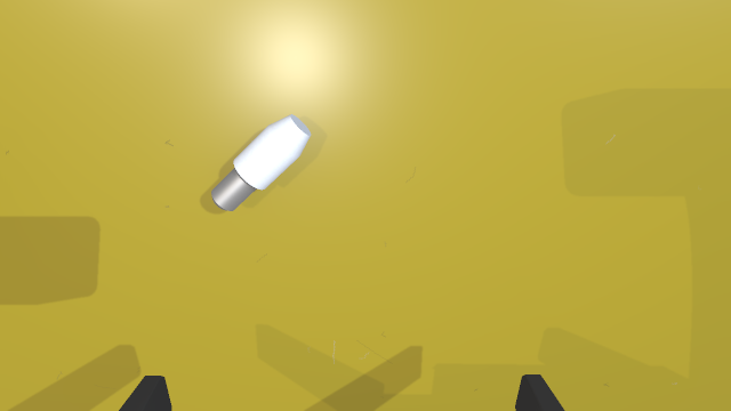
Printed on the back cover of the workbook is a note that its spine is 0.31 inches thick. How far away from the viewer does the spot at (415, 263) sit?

5.7 inches

